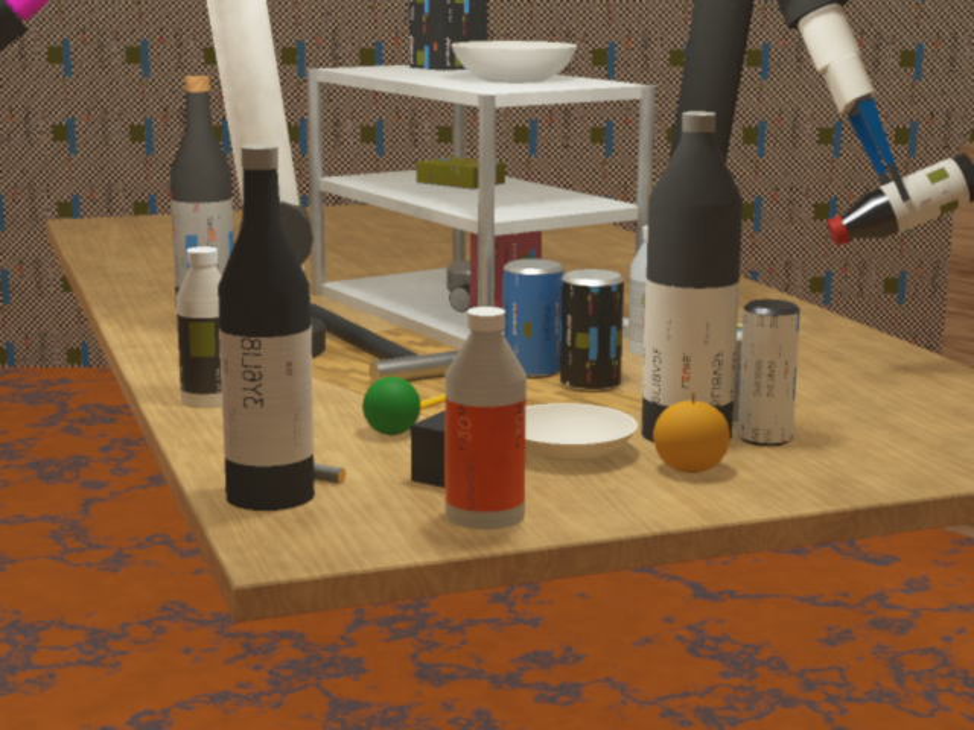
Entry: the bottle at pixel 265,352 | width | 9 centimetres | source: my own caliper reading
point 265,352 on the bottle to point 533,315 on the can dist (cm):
59
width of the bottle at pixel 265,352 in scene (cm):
9
